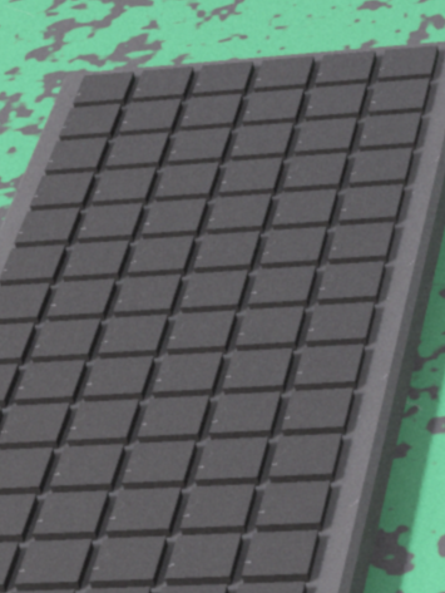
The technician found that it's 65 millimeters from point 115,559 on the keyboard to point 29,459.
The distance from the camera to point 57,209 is 1074 millimeters.
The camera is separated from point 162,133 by 1104 millimeters.
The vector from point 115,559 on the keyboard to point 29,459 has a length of 65 millimeters.
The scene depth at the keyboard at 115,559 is 900 millimeters.
